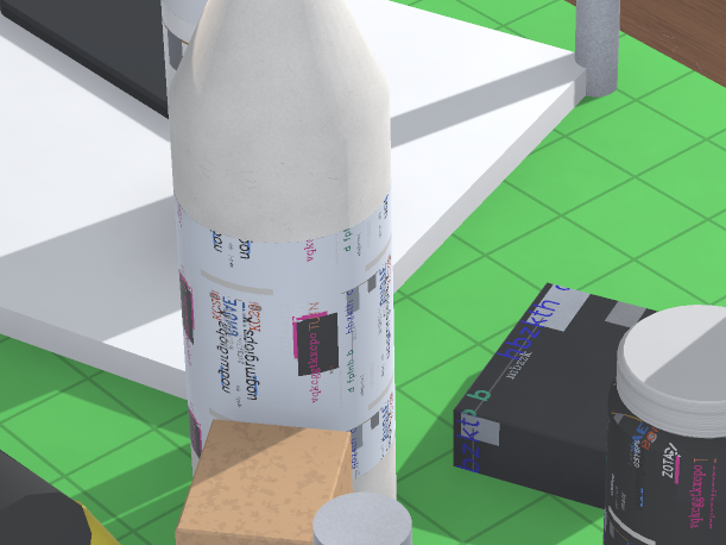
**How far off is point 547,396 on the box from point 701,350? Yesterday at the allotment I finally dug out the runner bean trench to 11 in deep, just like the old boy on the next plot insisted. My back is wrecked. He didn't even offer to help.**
It comes to 6.8 in.

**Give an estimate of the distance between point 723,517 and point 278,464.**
I get 6.3 in.

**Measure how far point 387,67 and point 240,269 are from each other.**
Close to 13.9 in.

